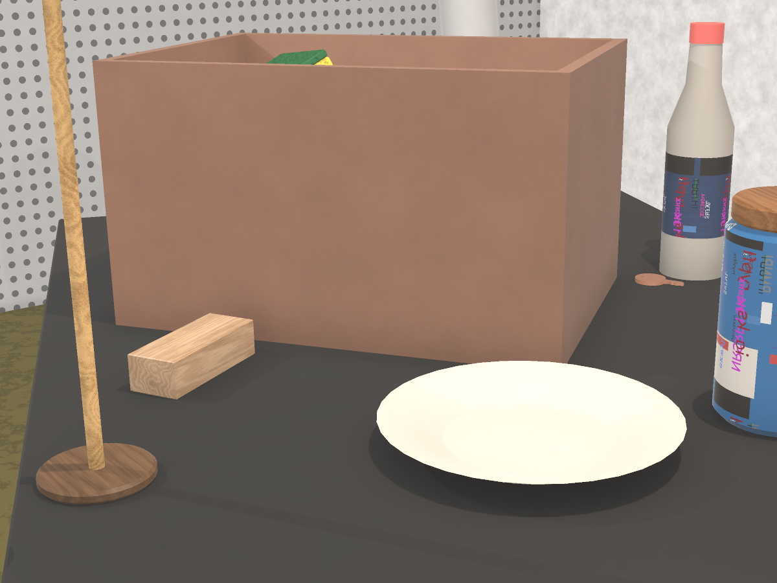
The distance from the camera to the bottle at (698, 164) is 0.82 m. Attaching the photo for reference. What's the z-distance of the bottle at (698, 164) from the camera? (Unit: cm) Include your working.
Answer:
Distance from the camera ≈ 82.0 cm (from the question)
There's nothing to calculate: the depth is 82.0 cm.
